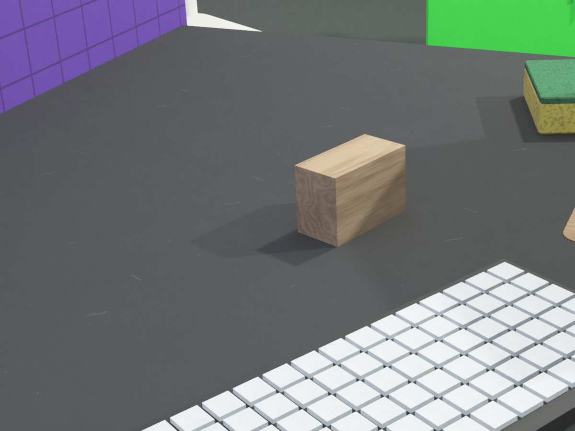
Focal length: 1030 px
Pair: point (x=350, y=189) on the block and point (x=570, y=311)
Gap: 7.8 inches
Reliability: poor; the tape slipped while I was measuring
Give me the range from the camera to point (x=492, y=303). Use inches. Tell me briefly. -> Point (x=492, y=303) is at a depth of 23.5 inches.
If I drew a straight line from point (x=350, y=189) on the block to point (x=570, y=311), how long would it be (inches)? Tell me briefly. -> The Euclidean distance from point (x=350, y=189) on the block to point (x=570, y=311) measures 7.1 inches.
